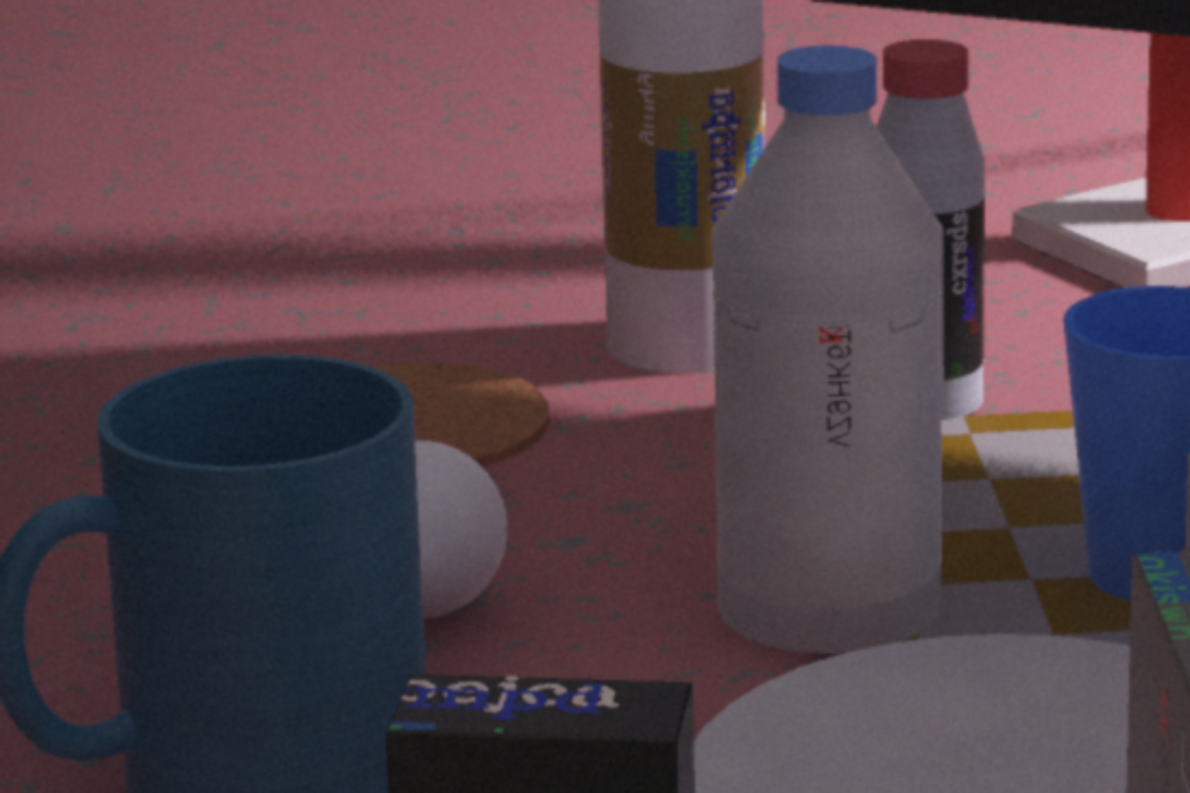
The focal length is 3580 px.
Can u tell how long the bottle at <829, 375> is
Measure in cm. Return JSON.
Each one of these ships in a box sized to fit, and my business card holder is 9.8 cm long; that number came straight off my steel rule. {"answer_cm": 18.4}
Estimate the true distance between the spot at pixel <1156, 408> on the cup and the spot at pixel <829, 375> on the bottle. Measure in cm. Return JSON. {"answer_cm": 10.5}
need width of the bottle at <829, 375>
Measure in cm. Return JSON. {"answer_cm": 6.7}
